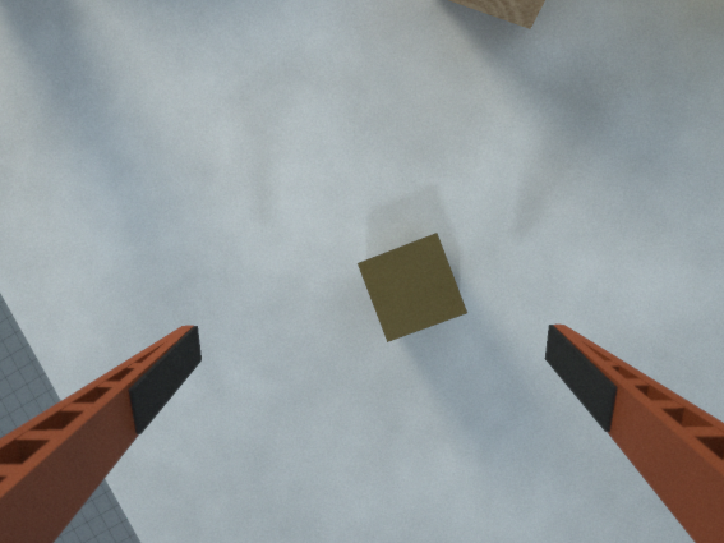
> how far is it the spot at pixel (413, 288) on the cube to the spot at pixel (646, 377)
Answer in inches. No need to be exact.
3 in
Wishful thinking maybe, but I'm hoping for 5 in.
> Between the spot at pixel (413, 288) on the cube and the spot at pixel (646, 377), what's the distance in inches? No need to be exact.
3 in
